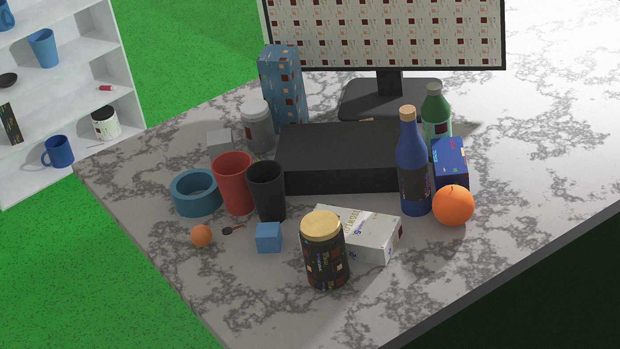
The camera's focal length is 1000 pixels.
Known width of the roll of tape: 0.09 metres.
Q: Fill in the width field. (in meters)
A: 0.09
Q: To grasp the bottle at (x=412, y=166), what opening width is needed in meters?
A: 0.06
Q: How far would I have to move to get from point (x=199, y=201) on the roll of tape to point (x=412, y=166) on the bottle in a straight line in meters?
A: 0.42
